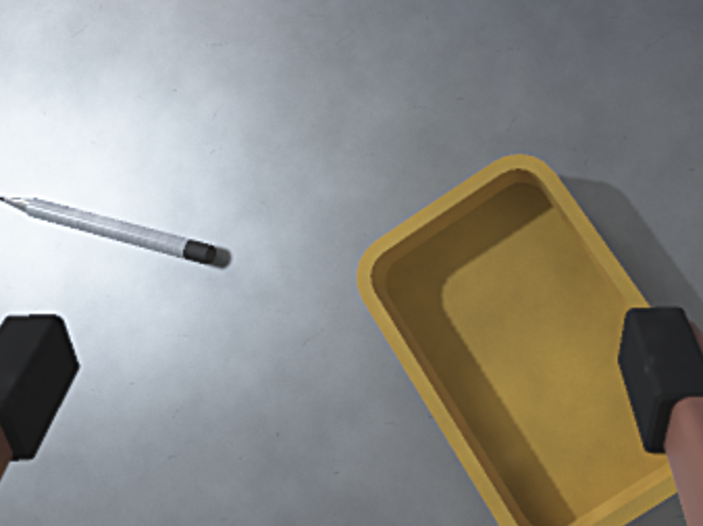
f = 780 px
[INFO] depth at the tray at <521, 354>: 40.4 centimetres.
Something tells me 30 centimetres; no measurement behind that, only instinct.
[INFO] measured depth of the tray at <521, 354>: 40.4 centimetres.
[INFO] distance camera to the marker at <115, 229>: 46.7 centimetres.
